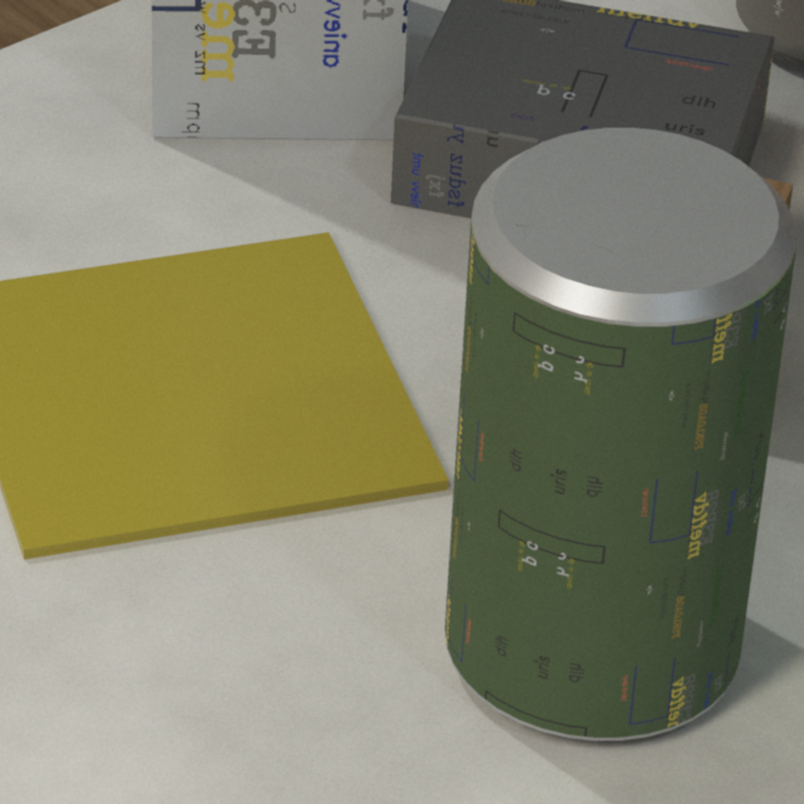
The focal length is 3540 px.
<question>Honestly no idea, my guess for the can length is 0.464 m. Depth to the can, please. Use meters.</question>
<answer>approximately 0.712 m</answer>
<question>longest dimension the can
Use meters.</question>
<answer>approximately 0.133 m</answer>
